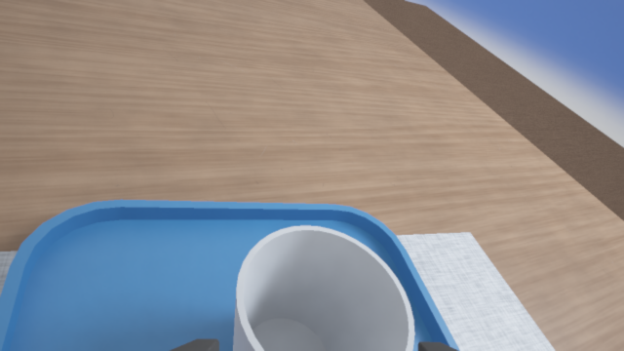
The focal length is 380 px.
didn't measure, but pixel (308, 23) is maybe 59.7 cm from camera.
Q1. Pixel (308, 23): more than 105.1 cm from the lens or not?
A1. No

